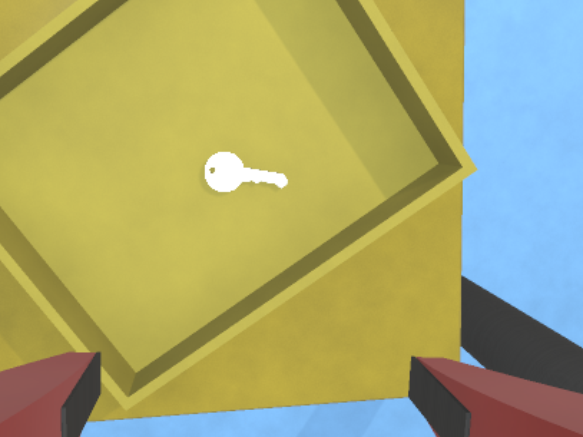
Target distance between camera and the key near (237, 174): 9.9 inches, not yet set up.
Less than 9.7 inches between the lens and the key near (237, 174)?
No
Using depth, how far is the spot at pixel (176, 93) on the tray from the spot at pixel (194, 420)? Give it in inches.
Roughly 33.2 inches
